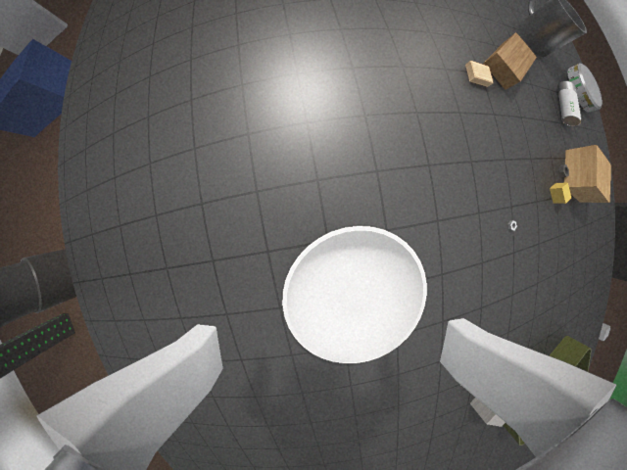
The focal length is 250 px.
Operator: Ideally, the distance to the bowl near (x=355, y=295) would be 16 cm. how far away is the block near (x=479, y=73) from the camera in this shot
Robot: Around 18.2 cm
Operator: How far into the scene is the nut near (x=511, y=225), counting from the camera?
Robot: Around 20.7 cm
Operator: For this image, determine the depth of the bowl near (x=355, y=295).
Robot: Around 21.1 cm
